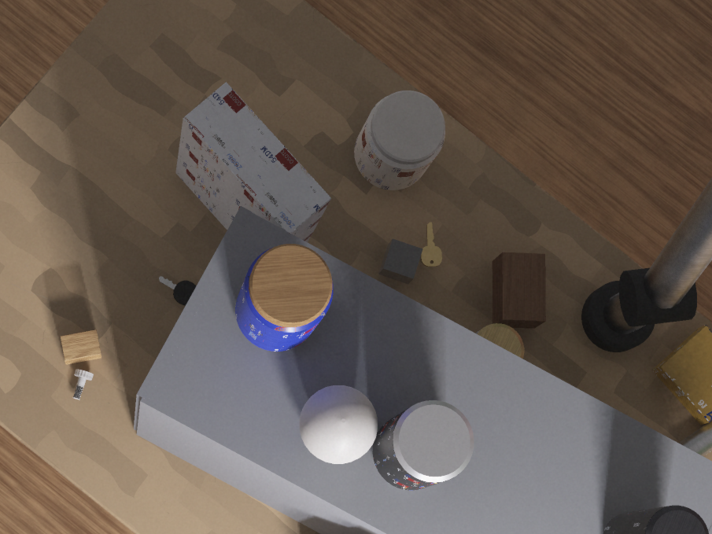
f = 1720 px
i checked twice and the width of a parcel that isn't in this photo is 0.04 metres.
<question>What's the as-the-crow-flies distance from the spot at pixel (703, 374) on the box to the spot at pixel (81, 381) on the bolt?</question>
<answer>0.66 metres</answer>
